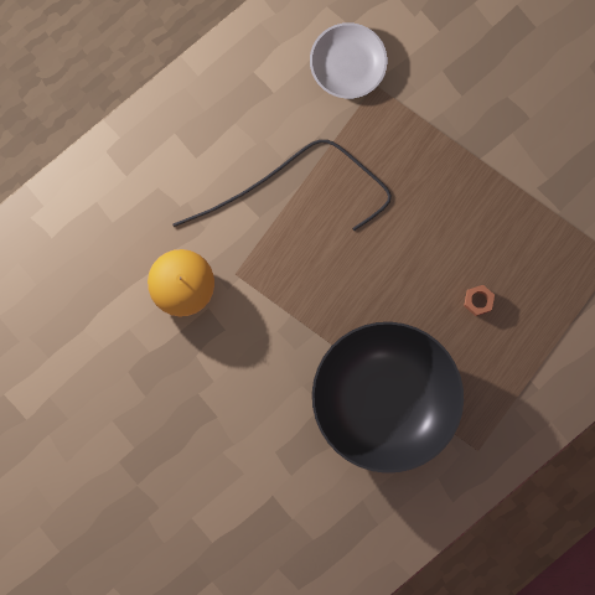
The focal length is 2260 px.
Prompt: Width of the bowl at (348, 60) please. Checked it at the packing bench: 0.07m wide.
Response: 0.07m wide.

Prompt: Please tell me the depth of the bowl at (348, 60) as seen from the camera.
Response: It's 2.09m away.

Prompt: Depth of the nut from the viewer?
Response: 2.05m from the camera.

